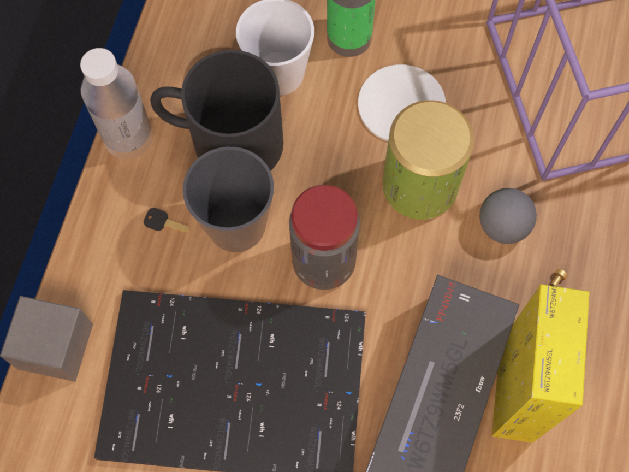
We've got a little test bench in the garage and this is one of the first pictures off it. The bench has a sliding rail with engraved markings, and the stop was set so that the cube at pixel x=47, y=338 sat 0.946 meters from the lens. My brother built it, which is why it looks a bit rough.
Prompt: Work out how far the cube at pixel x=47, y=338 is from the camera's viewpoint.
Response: 0.946 meters

